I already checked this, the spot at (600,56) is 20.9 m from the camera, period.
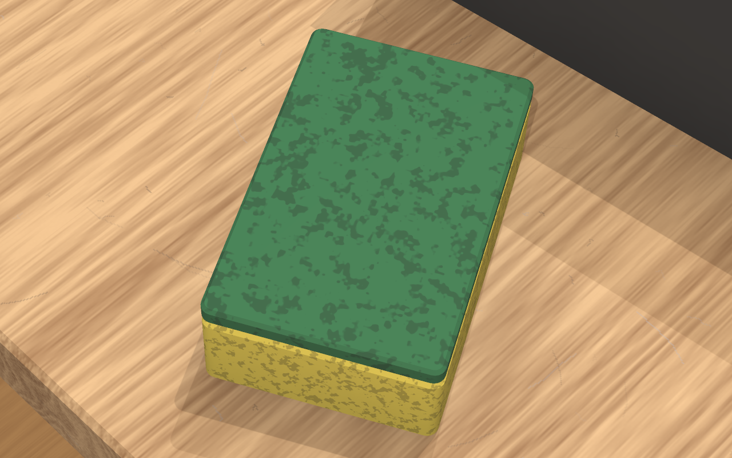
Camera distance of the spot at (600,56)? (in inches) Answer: That 20.9 m doesn't fit this picture. I'd estimate 20.9 inches.
